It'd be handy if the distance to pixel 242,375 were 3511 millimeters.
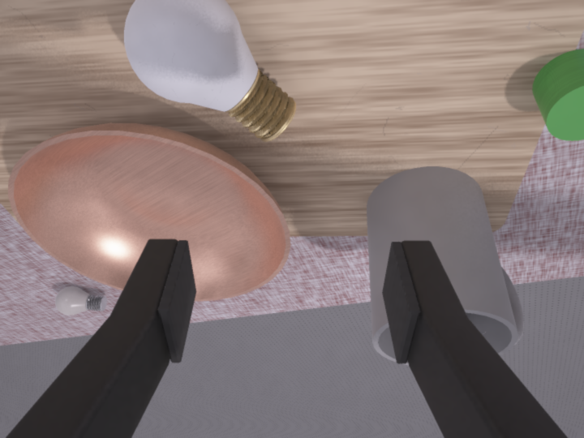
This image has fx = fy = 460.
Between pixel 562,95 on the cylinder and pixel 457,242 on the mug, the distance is 84 millimeters.
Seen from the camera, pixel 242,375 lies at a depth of 2437 millimeters.
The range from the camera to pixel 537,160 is 271 millimeters.
